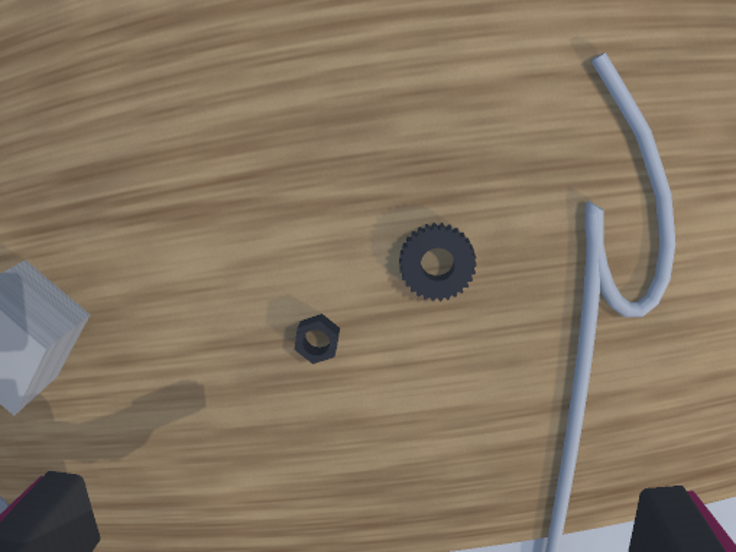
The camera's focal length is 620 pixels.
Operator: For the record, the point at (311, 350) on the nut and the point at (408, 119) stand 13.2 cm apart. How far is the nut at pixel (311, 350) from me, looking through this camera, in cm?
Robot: Approx. 33.4 cm.
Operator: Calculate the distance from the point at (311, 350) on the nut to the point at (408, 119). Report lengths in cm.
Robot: 13.2 cm.
